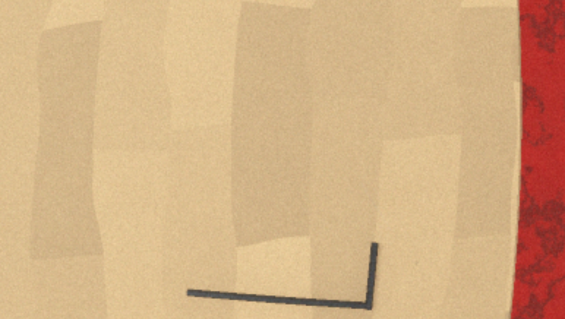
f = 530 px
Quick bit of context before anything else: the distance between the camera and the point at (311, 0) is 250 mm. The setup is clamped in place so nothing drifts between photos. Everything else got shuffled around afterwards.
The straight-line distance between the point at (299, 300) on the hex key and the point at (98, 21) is 171 mm.
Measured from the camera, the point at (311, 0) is 250 mm away.
